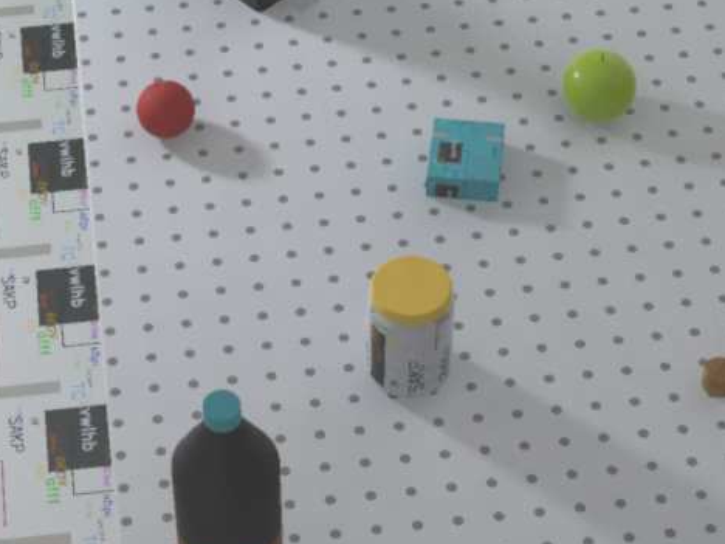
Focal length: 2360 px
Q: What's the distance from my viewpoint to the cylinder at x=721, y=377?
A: The cylinder at x=721, y=377 is at a depth of 7.3 feet.
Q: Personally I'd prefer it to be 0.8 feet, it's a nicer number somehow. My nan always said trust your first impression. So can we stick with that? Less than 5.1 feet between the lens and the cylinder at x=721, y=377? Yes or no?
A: no
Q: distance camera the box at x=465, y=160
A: The z-distance from the camera to the box at x=465, y=160 is 7.8 feet.
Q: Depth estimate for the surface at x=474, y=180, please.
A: The camera depth at the surface at x=474, y=180 is 7.8 feet.
